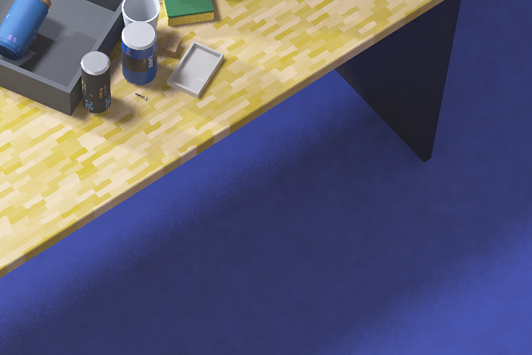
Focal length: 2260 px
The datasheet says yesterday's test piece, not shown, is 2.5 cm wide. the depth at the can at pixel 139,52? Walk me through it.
Actual size ~ 6.4 cm
Opposite edges: (122, 52), (156, 52)
Size in pixels = 156 - 122 = 34 px
Depth = focal length * actual size / size in pixels = 2260 * 6.4 / 34 = 425.4 cm
